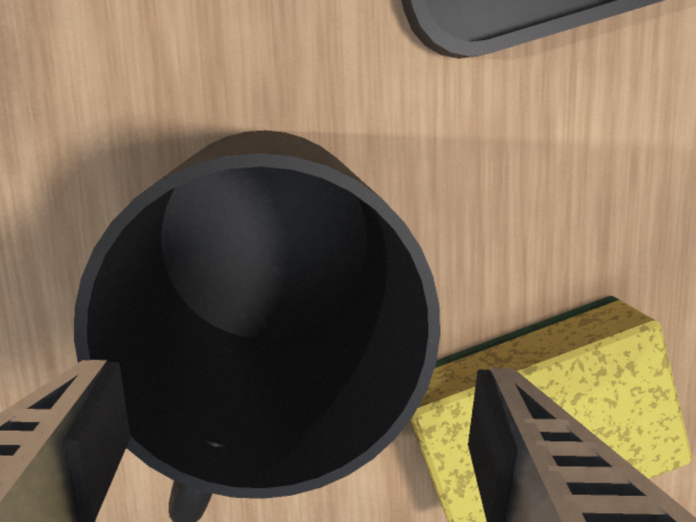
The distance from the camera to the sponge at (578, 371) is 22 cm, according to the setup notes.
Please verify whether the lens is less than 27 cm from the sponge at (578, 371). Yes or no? yes
